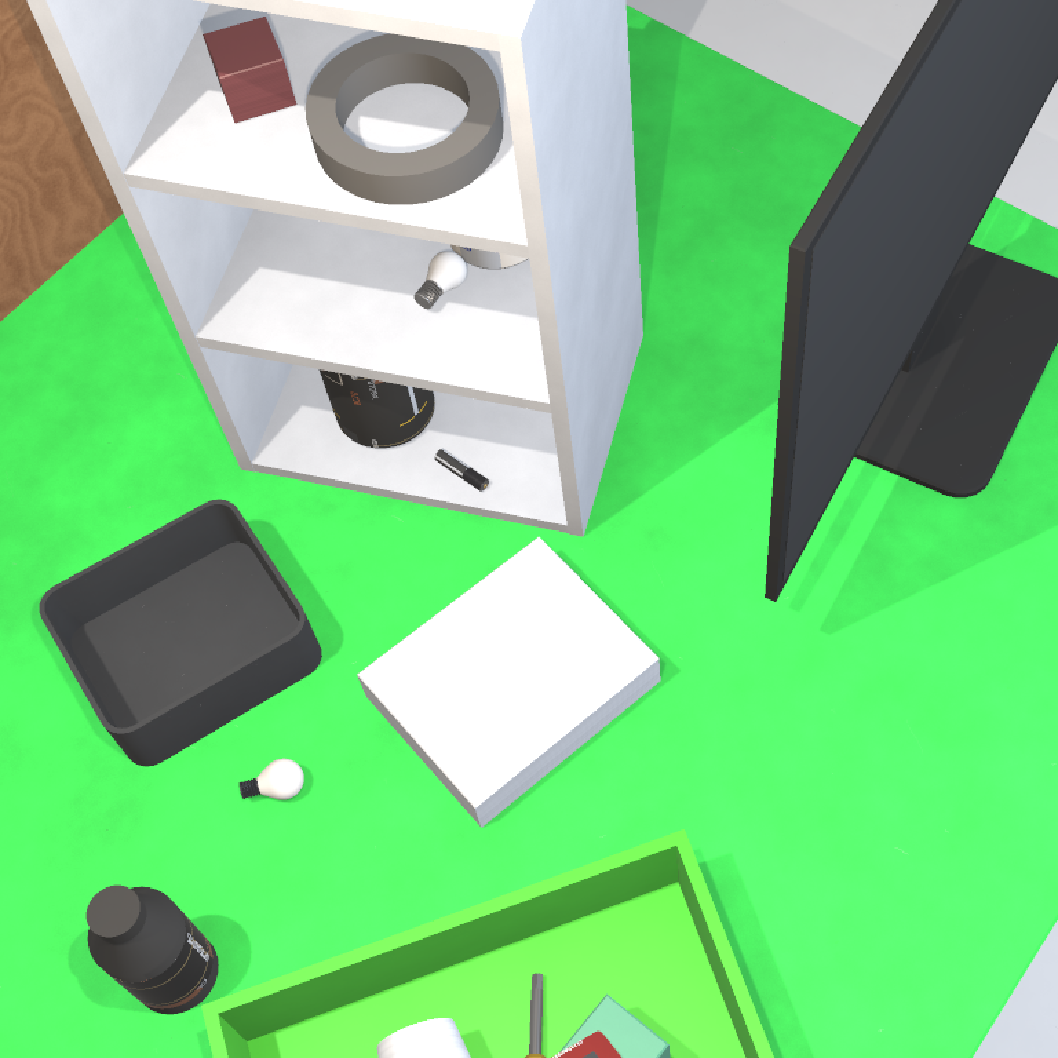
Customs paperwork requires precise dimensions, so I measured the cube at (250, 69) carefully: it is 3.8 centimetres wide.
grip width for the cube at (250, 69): 3.8 centimetres
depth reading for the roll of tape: 94.1 centimetres
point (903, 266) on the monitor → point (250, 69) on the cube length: 39.9 centimetres
